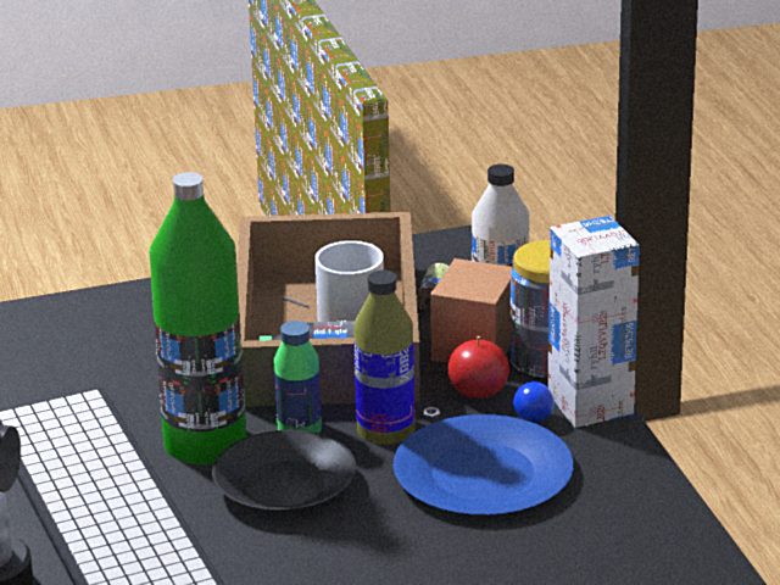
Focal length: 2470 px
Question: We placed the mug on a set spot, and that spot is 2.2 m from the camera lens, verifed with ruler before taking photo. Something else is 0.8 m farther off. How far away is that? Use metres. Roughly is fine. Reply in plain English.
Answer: It works out to 3 m.

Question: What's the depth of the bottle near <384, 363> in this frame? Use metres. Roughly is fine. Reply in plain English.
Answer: The range from the camera to the bottle near <384, 363> is 2.1 m.

